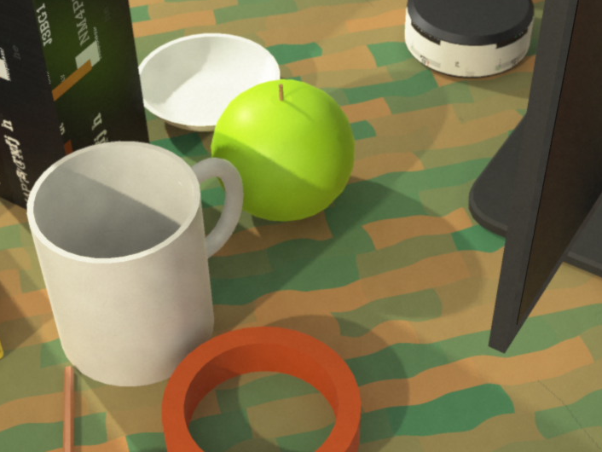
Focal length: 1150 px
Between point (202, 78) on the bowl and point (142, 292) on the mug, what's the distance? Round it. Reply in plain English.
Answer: Approximately 10in.
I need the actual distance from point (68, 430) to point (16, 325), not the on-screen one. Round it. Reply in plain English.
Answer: About 3in apart.
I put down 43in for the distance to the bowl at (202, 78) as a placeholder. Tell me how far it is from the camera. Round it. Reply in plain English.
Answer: 30in, roughly.
